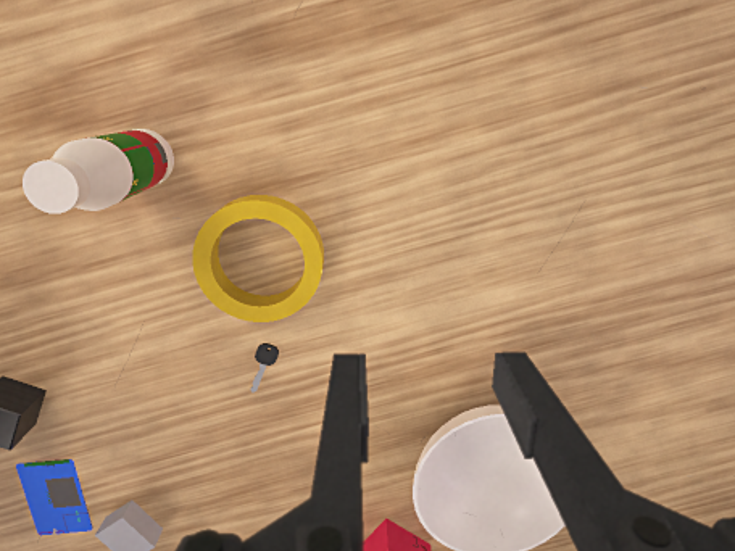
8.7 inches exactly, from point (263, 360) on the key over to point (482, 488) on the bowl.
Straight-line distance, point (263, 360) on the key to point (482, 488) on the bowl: 8.7 inches.
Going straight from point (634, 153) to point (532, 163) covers 2.9 inches.
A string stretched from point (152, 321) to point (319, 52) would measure 9.2 inches.
